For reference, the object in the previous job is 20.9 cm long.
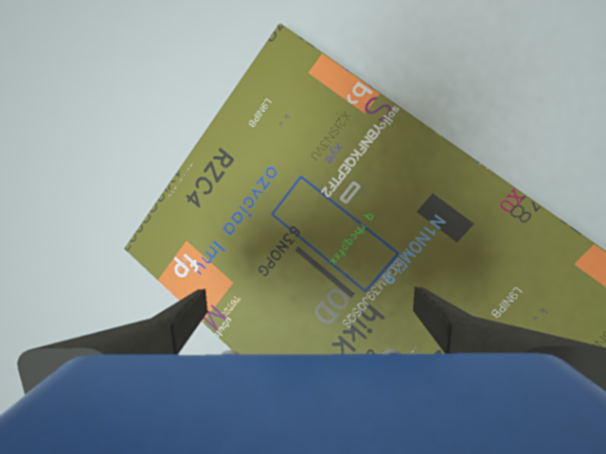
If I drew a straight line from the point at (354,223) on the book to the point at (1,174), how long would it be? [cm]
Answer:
25.2 centimetres.
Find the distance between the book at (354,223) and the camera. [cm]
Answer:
13.8 centimetres.
